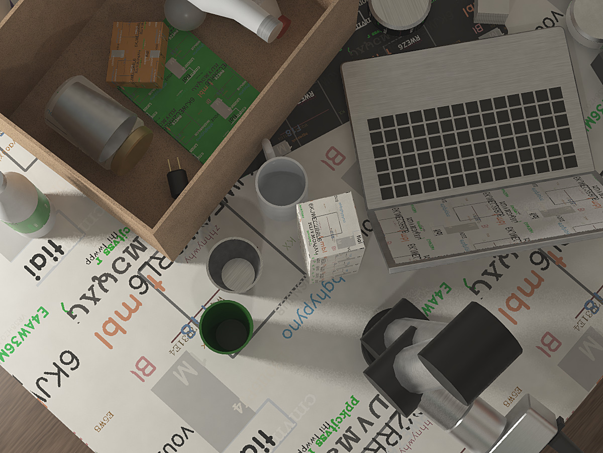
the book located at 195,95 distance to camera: 164 centimeters
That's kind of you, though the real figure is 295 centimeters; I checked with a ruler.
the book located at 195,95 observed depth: 295 centimeters
